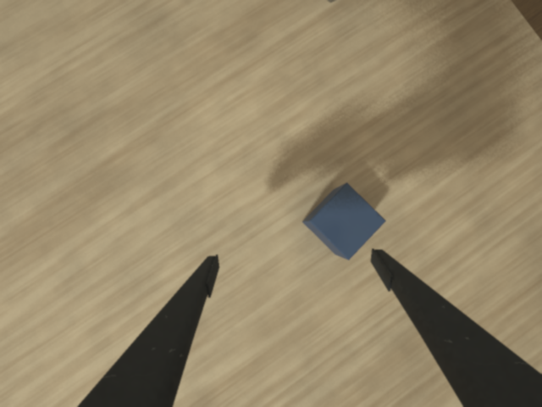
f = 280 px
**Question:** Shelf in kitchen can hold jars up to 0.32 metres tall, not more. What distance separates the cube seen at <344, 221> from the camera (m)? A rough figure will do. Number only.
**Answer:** 0.2

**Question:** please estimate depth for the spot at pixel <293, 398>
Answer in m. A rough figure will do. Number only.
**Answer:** 0.23

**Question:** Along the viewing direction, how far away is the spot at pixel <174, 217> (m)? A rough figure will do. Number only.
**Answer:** 0.24

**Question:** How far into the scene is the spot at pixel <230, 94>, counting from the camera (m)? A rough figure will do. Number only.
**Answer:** 0.25

